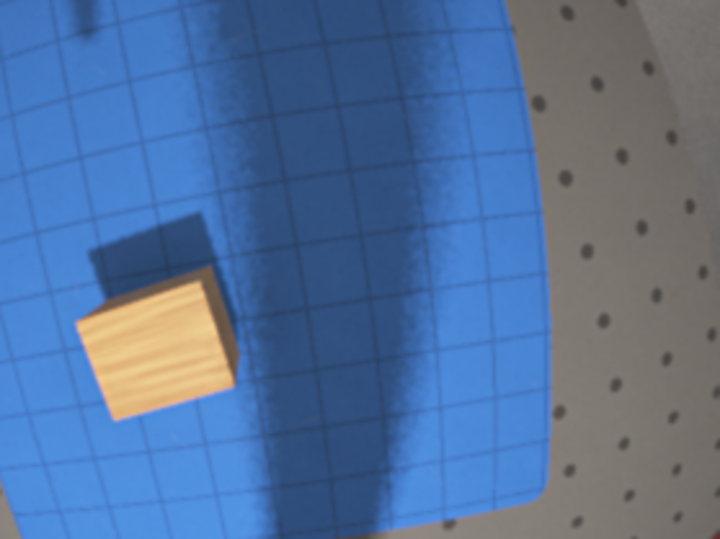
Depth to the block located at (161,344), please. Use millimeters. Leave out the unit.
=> 275
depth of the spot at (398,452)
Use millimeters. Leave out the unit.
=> 370
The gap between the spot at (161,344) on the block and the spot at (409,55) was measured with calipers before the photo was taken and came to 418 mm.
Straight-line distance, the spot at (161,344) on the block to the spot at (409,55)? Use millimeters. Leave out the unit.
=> 418
